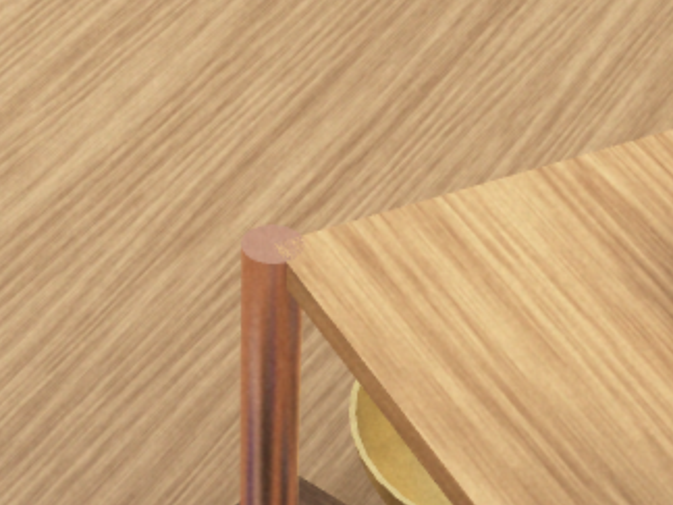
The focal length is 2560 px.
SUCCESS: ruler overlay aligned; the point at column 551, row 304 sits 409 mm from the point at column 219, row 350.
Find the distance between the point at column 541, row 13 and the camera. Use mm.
1338
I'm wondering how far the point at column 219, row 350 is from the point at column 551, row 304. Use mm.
409
